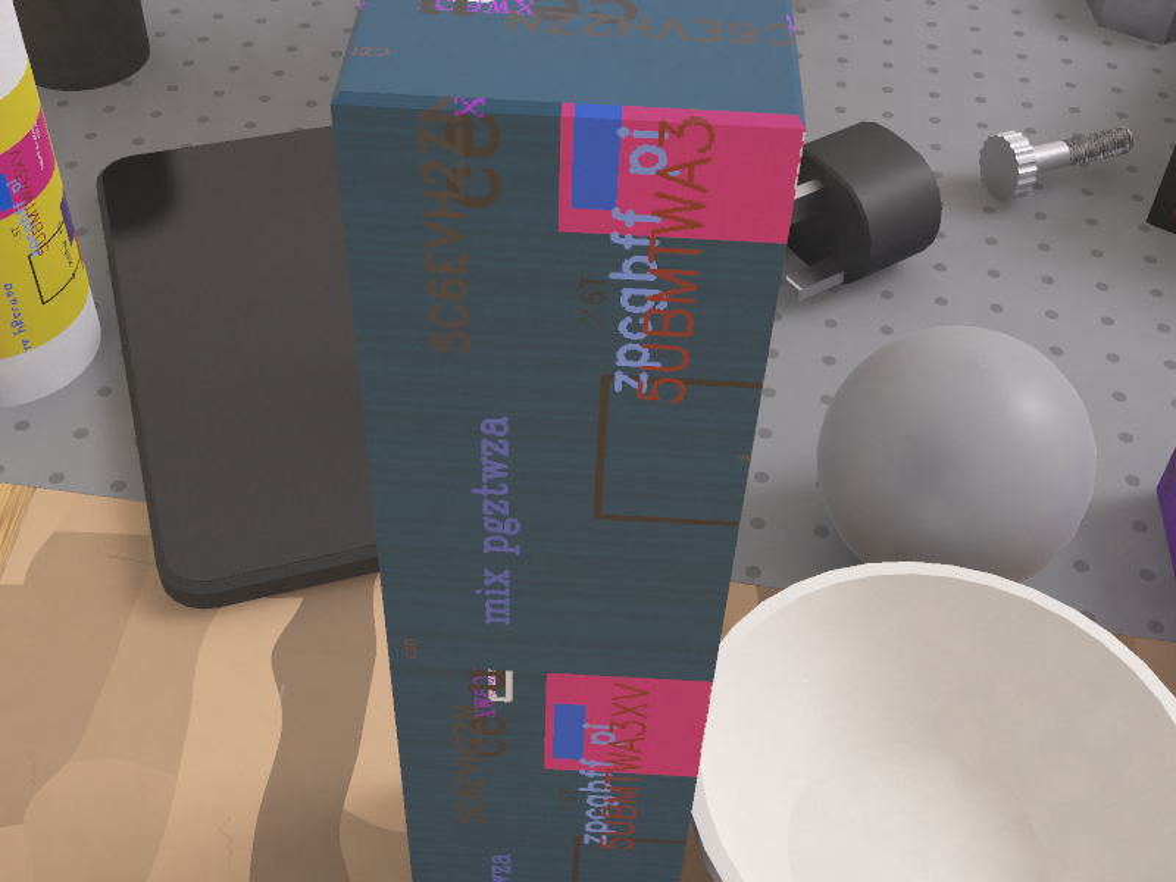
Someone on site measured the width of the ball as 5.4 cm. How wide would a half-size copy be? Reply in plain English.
Going by the figure you gave, it's 2.7 cm.

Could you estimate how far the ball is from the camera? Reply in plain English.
The depth is 27.8 cm.

